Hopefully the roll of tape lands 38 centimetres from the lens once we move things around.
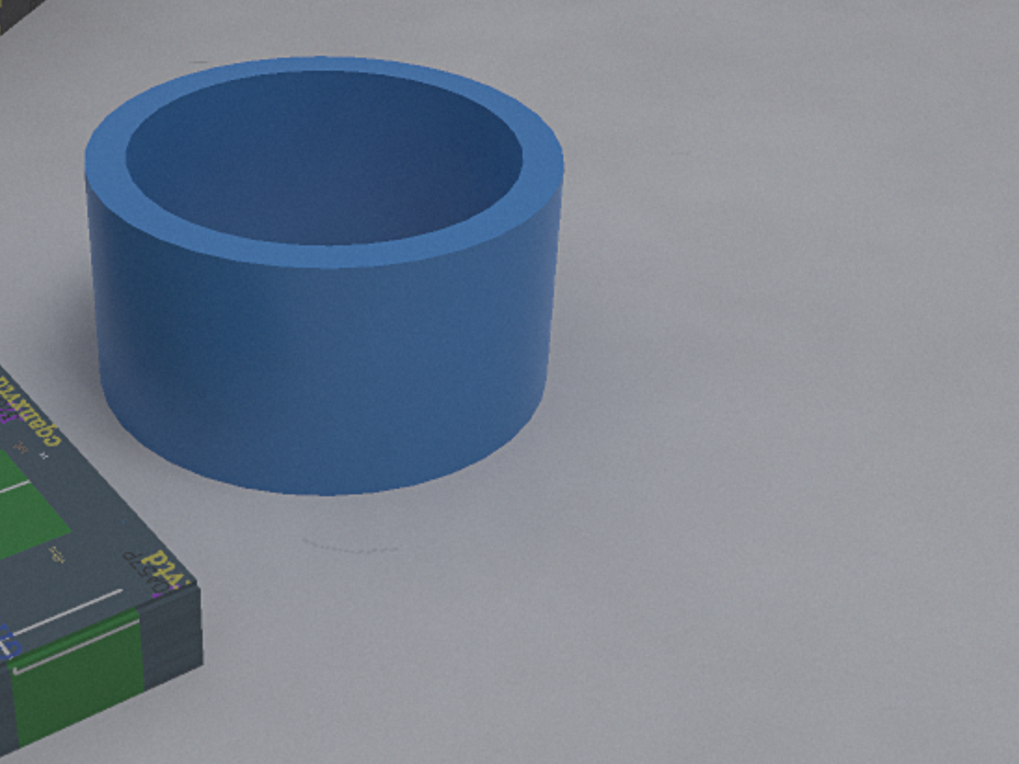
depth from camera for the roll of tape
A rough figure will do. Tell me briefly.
Somewhere near 29 centimetres.
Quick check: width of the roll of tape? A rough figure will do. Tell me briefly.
9 centimetres, roughly.
